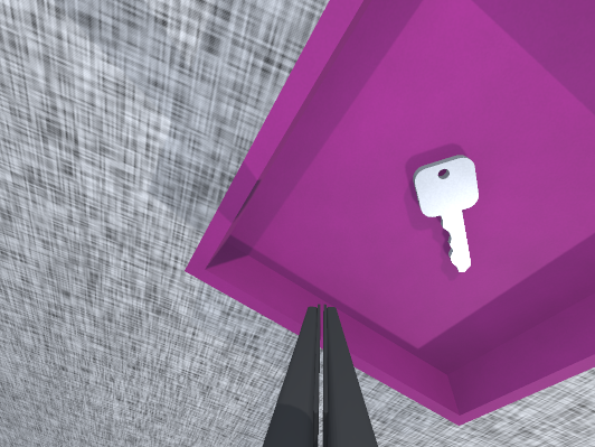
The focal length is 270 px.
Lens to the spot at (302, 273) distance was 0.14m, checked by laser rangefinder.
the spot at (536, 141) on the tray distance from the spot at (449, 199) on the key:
0.034m.
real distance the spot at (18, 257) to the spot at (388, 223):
0.223m.
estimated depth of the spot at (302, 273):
0.14m.
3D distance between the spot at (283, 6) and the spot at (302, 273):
0.111m.
